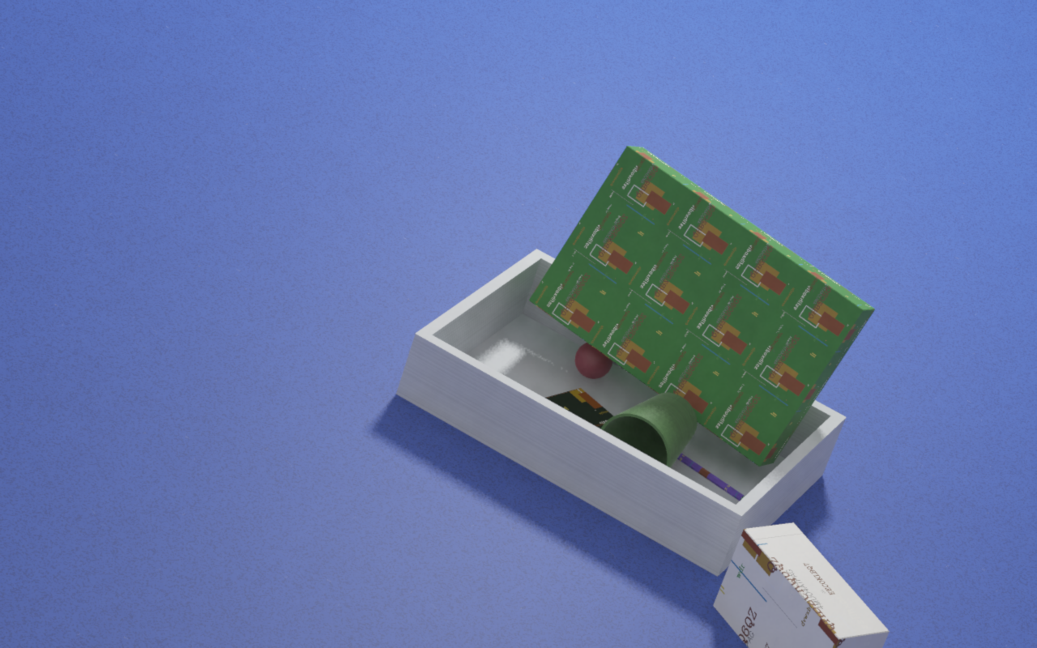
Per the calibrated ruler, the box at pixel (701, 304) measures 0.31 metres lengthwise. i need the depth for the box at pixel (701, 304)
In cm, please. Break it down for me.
Physical span = 31.0 cm (your figure)
Endpoints: (578, 221), (820, 390)
Apparent span = √((820 − 578)² + (390 − 221)²) = 295 px
Focal length ≈ 3210 px
Distance from the camera = focal length × physical span / apparent span = 3210 × 31.0 / 295 = 337.3 cm
